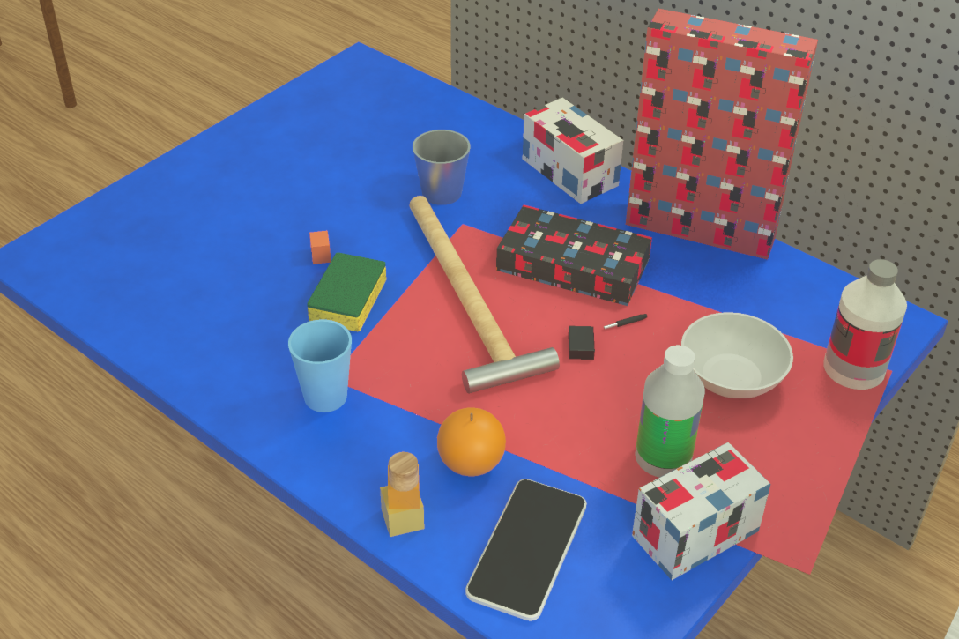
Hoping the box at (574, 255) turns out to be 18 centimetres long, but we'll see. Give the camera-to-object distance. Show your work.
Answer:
Actual size ~ 17.8 cm
Endpoints: (504, 237), (642, 272)
Apparent size = sqrt((642 - 504)**2 + (272 - 237)**2) = 142 px
Focal length ~ 1270 px
Distance = focal length * actual size / apparent size = 1270 * 17.8 / 142 = 159.2 cm
